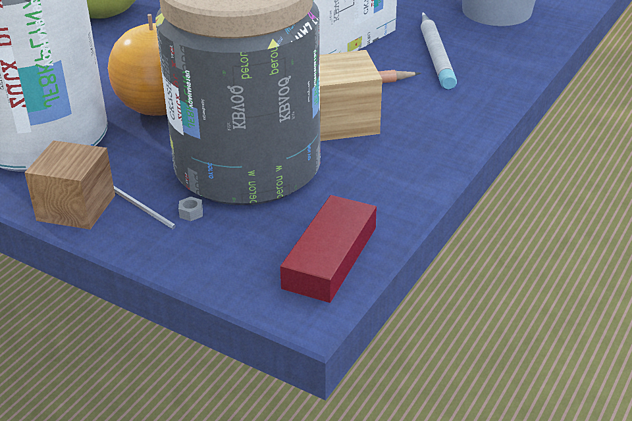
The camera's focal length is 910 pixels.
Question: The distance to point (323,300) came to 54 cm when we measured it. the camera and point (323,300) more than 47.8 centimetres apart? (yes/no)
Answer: yes

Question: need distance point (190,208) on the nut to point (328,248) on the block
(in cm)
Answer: 10.7

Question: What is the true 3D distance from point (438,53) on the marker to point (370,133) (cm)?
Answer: 12.3

